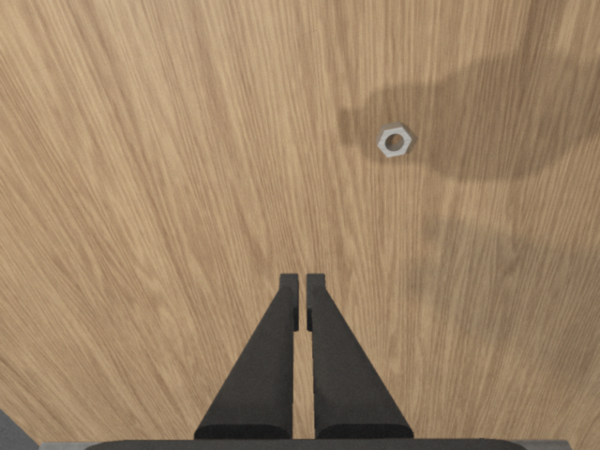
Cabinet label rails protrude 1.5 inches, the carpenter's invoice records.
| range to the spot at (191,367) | 16.9 inches. |
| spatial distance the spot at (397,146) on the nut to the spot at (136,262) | 9.2 inches. |
